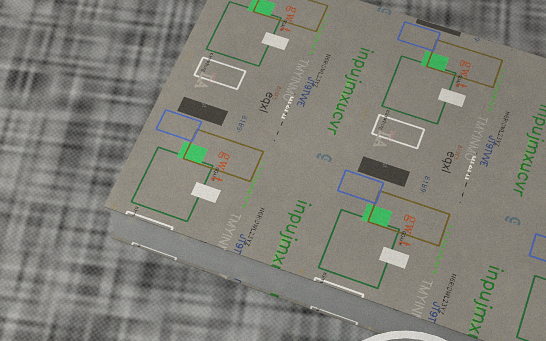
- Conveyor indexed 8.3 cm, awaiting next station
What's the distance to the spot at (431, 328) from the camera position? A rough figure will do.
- 53 cm
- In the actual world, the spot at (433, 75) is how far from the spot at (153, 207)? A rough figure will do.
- 15 cm
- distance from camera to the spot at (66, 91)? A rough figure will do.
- 62 cm
